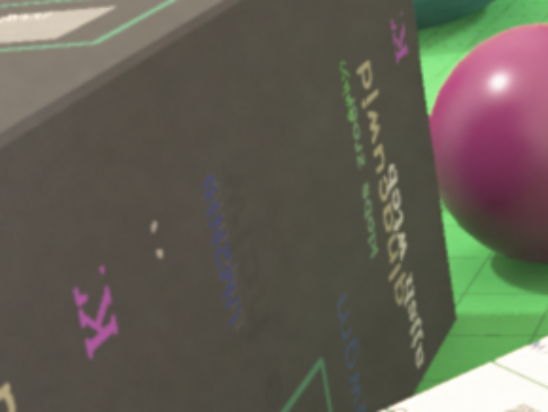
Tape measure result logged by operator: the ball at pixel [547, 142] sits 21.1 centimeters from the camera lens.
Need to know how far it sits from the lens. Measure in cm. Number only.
21.1
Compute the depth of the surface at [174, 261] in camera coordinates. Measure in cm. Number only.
13.3
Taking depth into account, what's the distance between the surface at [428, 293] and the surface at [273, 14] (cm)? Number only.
6.2
